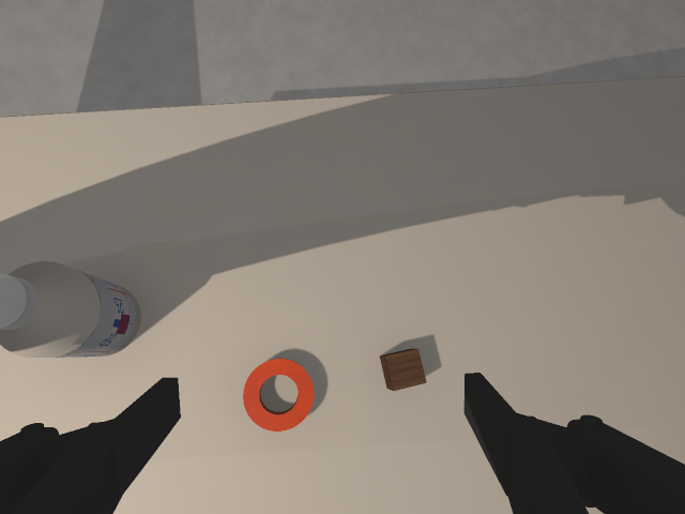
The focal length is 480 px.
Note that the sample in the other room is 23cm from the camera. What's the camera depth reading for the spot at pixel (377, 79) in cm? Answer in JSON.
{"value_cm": 126.9}

